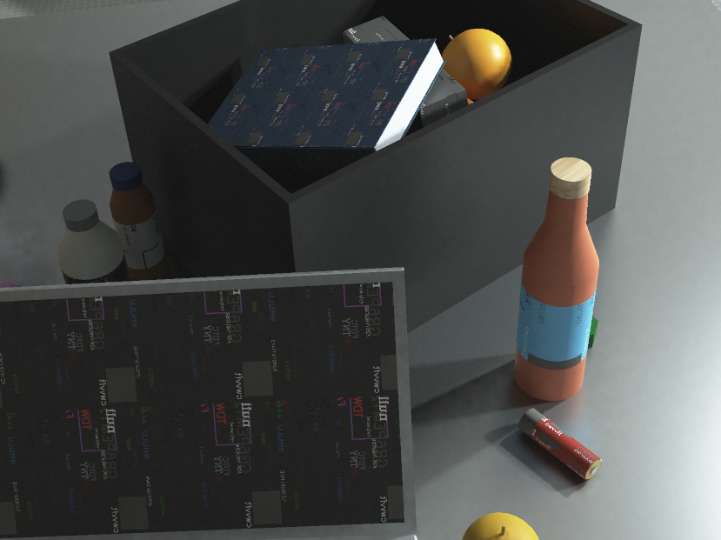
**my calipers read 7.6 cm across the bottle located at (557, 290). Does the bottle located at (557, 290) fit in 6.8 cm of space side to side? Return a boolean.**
False

